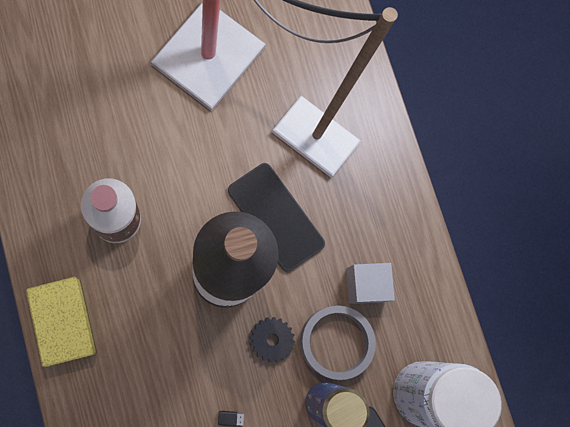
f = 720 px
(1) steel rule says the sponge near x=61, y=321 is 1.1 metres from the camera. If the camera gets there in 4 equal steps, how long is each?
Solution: 0.275 metres
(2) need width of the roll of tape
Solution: Roughly 0.114 metres
